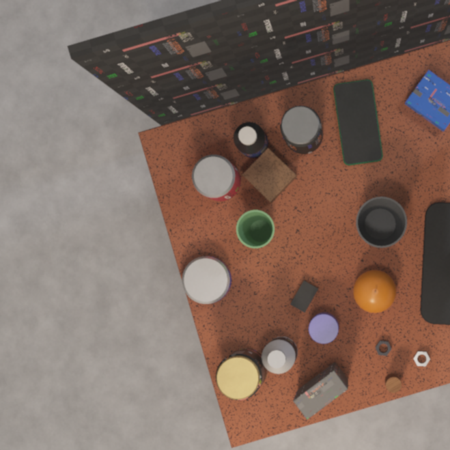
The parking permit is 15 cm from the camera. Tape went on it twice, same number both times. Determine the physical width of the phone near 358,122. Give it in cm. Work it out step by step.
Depth ≈ 201.1 cm
Edges: (338, 125), (378, 119)
Size in pixels = √((378 - 338)² + (125 - 119)²) = 40 px
Focal length ≈ 1120 px
Physical size = depth × size in pixels / focal length = 201.1 × 40 / 1120 = 7.2 cm
